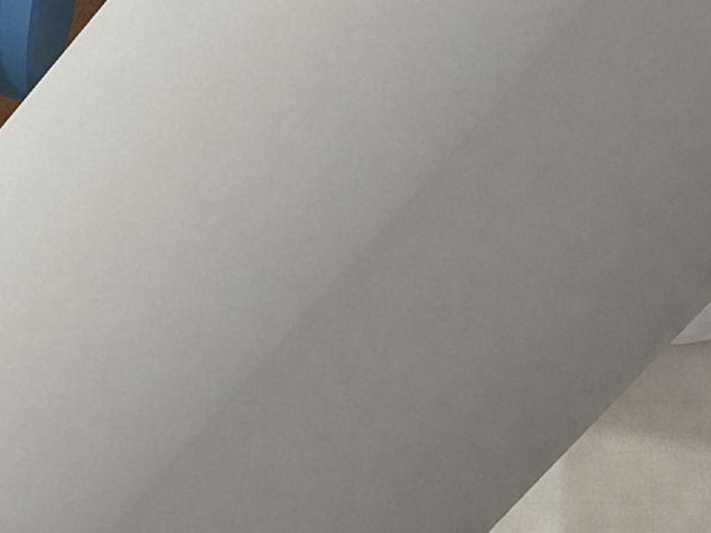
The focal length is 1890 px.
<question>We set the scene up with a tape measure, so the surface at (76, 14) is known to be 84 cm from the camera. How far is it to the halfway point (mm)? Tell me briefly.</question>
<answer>Going by the figure you gave, it's 420 millimetres.</answer>
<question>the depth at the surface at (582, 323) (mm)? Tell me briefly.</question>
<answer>That's 204 millimetres.</answer>
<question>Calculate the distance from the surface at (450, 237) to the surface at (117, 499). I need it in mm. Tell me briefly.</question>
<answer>I get 45 millimetres.</answer>
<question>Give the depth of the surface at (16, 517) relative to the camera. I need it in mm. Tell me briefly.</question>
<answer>Depth: 203 millimetres.</answer>
